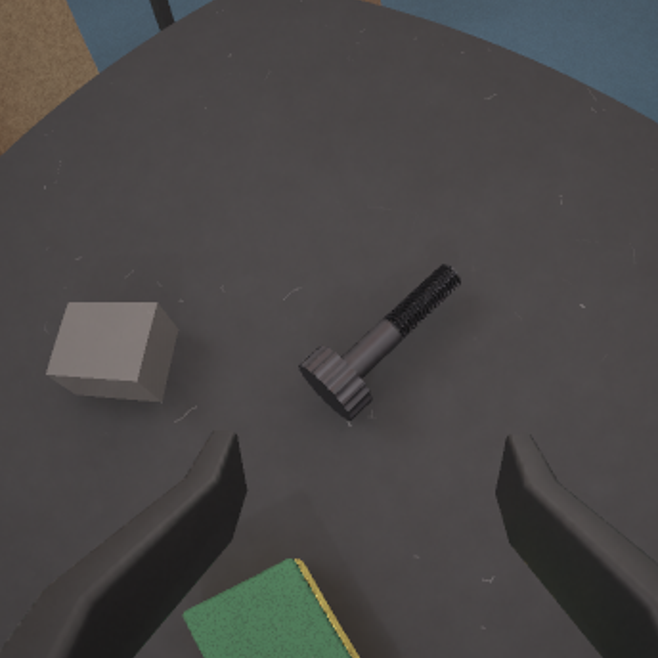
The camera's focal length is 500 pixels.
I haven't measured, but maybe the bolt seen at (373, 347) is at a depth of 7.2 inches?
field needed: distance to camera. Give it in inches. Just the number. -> 9.7
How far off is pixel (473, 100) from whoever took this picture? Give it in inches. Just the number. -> 14.6
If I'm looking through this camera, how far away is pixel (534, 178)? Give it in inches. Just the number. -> 12.8
